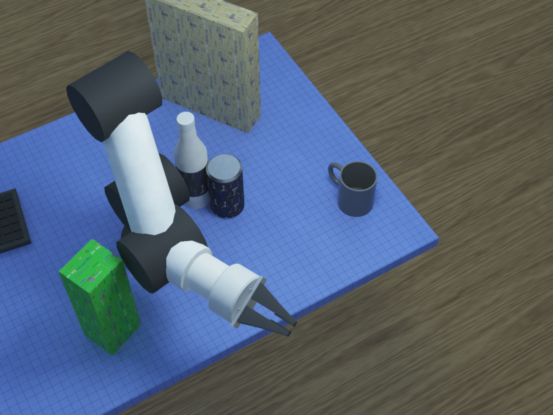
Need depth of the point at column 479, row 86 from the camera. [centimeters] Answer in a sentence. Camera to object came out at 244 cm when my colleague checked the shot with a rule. That's given as 244 cm.
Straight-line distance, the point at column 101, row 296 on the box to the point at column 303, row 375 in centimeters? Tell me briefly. Straight line: 93 cm.
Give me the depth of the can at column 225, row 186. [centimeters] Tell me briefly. 128 cm from the camera.
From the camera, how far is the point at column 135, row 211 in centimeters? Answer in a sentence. The camera is 108 cm from the point at column 135, row 211.
